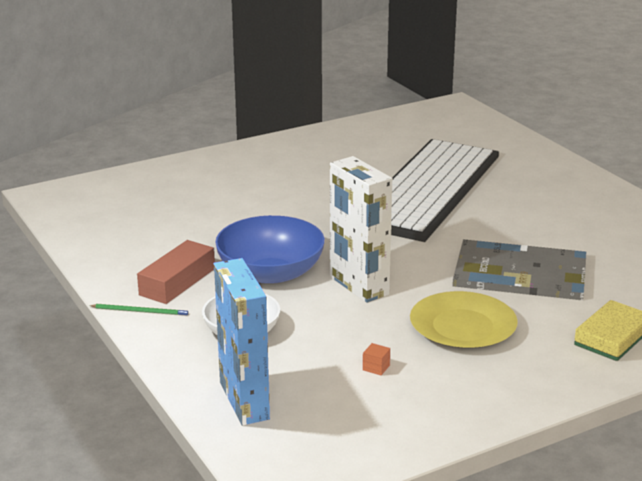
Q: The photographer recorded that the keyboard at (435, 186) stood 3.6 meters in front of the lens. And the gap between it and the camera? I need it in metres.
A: 3.6 meters.
